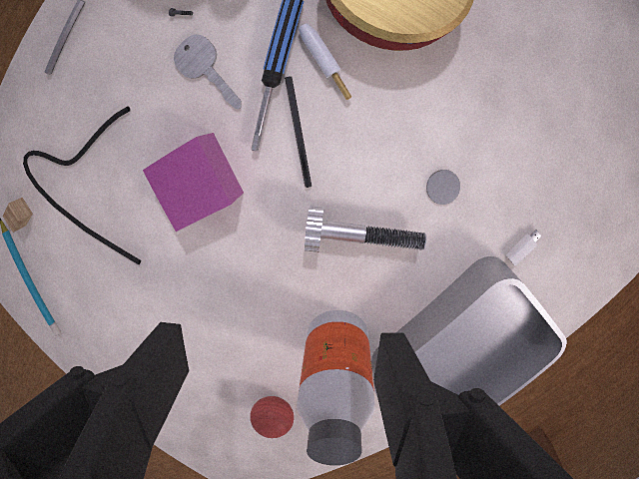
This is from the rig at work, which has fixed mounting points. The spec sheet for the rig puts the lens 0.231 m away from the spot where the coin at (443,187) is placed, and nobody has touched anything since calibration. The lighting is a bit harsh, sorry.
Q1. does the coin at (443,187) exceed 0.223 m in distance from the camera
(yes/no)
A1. yes

